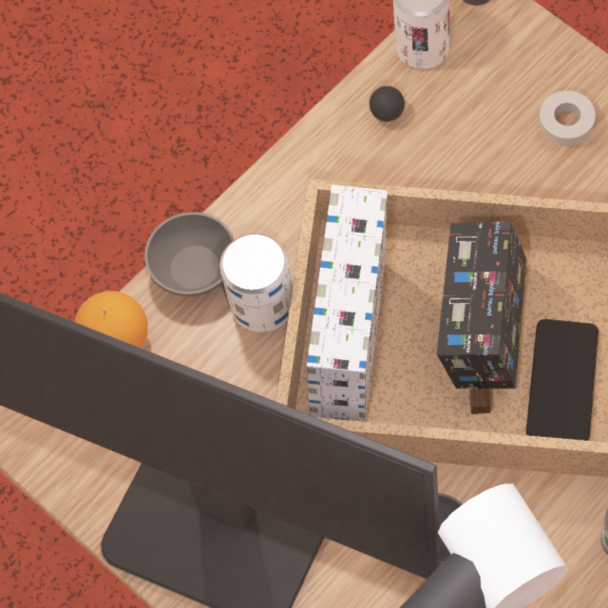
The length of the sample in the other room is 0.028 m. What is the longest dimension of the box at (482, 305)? Roughly 0.18 m at its longest.
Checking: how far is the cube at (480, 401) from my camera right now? Roughly 2.05 m.
